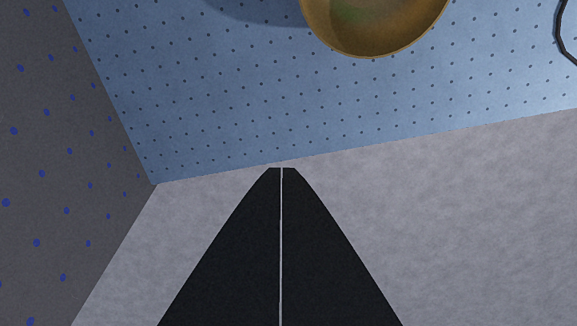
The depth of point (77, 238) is 15 inches.
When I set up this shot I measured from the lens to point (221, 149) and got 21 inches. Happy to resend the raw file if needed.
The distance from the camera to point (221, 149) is 21 inches.
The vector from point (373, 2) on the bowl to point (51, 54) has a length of 16 inches.
